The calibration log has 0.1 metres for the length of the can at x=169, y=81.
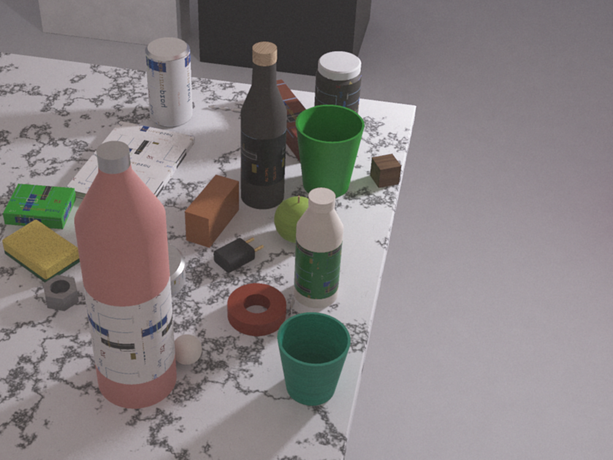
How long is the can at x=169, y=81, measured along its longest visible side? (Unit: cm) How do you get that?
Physical size ≈ 10.0 cm (as stated)
There's nothing to calculate: the length is 10.0 cm.
